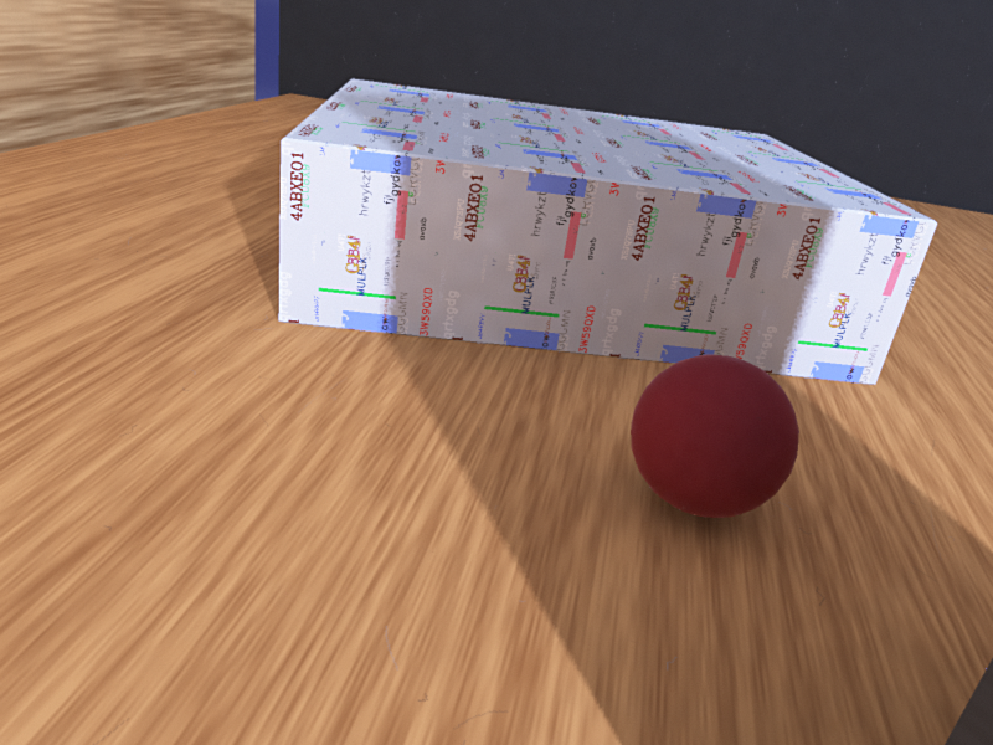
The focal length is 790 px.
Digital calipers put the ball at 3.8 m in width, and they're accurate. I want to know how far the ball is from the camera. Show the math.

3.8 m can't be right, so I'll go by the picture.
Actual size ≈ 3.8 cm
Edges: (631, 436), (798, 436)
Size in pixels = 798 - 631 = 167 px
Distance = focal length * actual size / size in pixels = 790 * 3.8 / 167 = 18.0 cm
